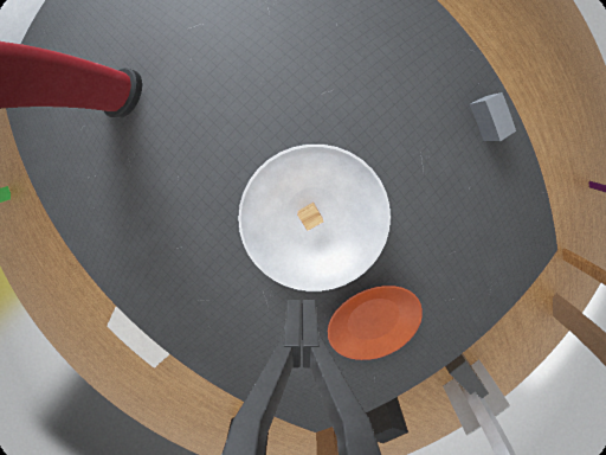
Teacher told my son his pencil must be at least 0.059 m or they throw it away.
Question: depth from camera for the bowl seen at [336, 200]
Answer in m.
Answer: Roughly 0.325 m.

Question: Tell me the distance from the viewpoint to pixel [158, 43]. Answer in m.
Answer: Roughly 0.248 m.

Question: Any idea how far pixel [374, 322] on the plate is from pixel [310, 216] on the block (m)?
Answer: Roughly 0.242 m.

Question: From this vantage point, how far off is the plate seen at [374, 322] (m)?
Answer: Roughly 0.391 m.

